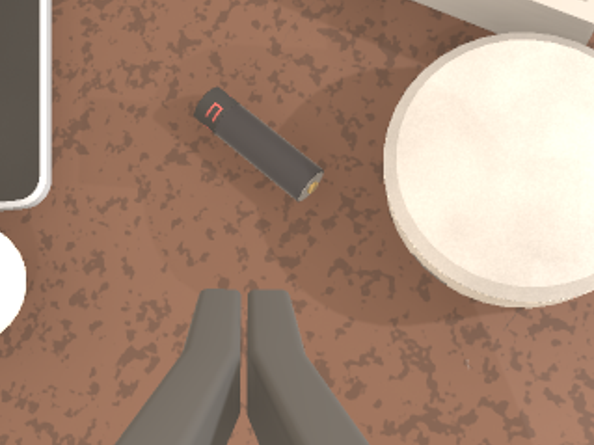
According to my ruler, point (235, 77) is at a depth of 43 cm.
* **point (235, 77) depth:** 43 cm
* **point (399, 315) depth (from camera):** 40.3 cm
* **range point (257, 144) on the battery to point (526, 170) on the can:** 11.9 cm
